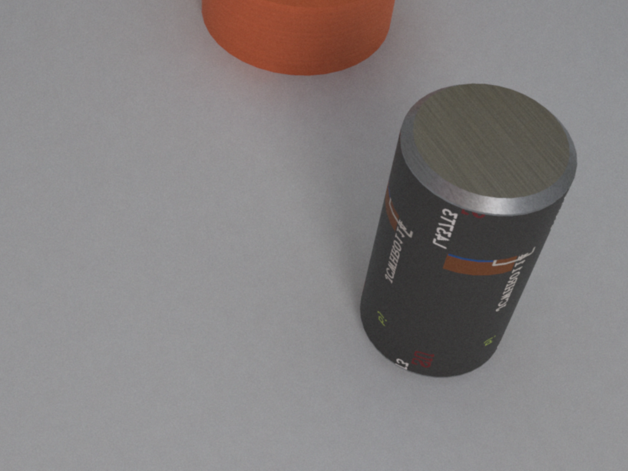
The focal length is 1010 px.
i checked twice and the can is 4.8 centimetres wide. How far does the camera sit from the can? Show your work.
Physical size ~ 4.8 cm (given)
Opposite edges: (384, 196), (535, 264)
Size in the image = sqrt((535 - 384)**2 + (264 - 196)**2) = 166 px
Distance = focal length * physical size / size in the image = 1010 * 4.8 / 166 = 29.2 cm
